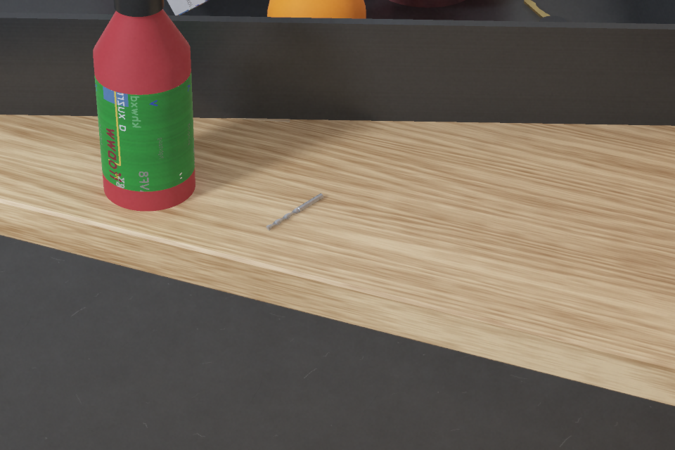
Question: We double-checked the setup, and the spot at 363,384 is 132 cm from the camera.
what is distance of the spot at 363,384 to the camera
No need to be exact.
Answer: 132 cm.

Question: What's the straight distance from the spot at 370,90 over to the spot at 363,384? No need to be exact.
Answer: 60 cm.

